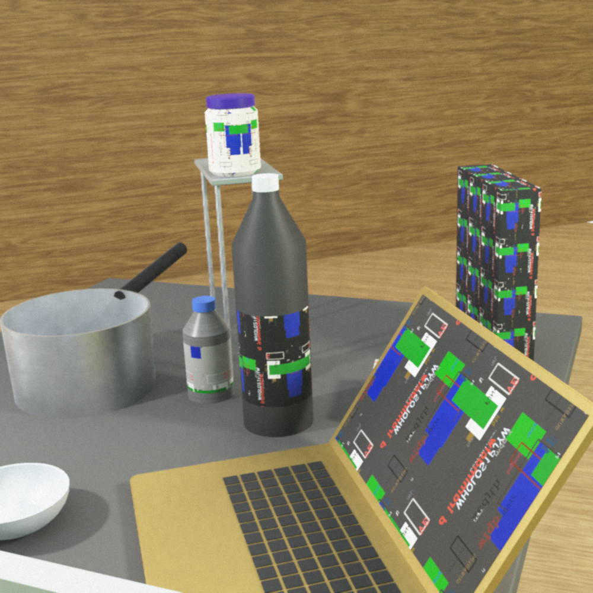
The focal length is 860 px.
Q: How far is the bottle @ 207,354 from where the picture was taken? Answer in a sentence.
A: It's roughly 1.125 m from the lens.
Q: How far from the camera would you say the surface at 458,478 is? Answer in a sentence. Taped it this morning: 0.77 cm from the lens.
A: About 0.767 m, going by the photo. Is 0.77 cm a typo?
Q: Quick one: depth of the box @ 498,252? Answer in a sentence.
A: The camera is 1.101 m from the box @ 498,252.
